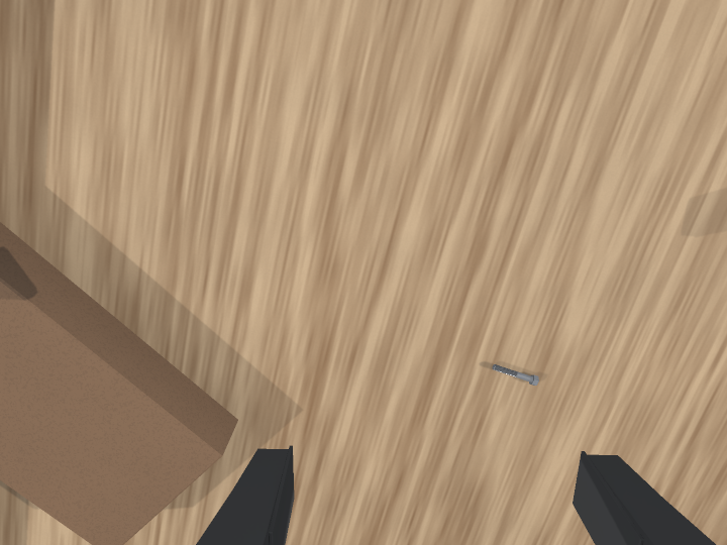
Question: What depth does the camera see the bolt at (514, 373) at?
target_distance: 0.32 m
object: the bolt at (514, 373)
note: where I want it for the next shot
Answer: The depth is 0.236 m.

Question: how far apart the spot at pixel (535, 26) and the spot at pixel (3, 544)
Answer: ~0.383 m

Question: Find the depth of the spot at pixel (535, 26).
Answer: 0.194 m or so.

